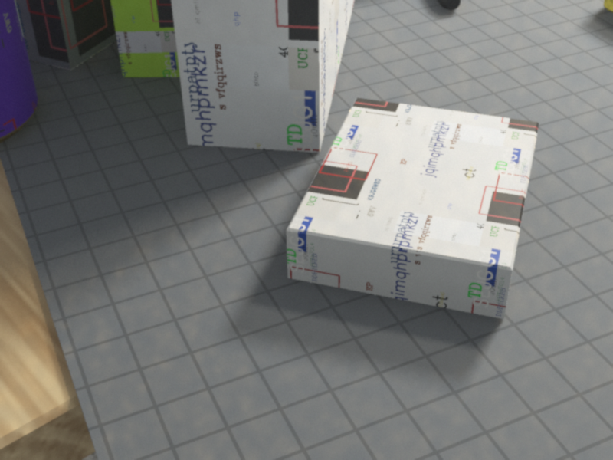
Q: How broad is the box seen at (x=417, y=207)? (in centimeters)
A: 7.3 cm
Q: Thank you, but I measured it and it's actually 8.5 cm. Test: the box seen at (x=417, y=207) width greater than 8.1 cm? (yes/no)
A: Yes
